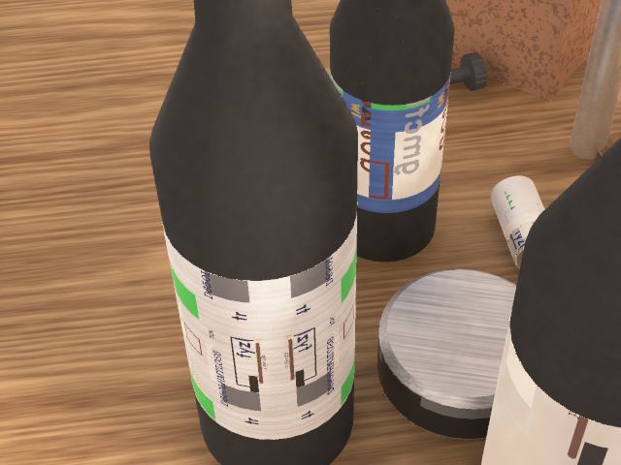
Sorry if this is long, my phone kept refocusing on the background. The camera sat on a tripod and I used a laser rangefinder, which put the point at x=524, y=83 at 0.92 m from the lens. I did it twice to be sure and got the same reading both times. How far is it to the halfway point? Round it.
0.46 m

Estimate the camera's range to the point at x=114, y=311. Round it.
roughly 0.77 m

